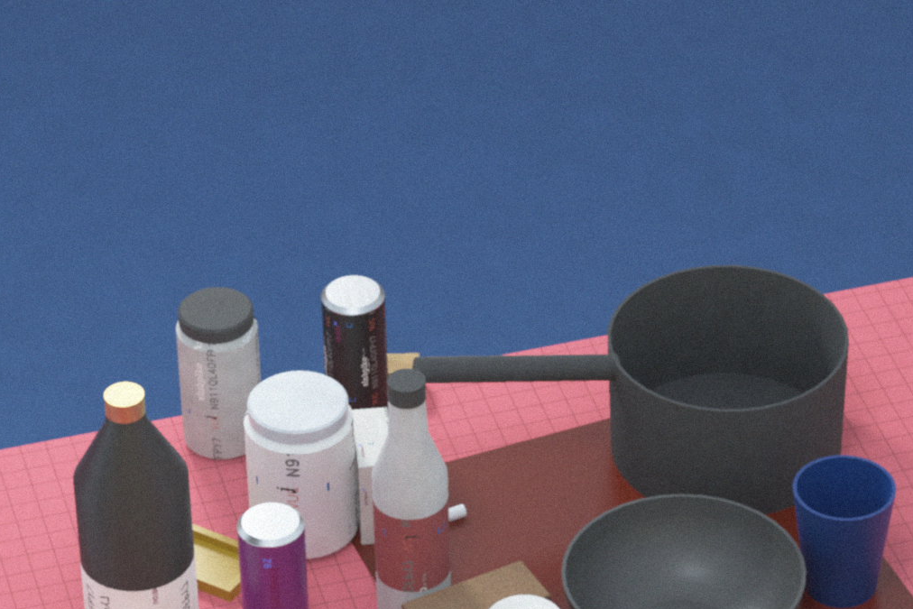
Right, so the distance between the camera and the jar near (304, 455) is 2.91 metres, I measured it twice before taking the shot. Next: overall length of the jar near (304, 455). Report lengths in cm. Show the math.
Distance from the camera ≈ 291.0 cm (as stated)
Opposite edges: (295, 371), (306, 554)
Size in pixels = √((306 − 295)² + (554 − 371)²) = 183 px
Focal length ≈ 4550 px
True size = distance from the camera × size in pixels ÷ focal length = 291.0 × 183 ÷ 4550 = 11.7 cm
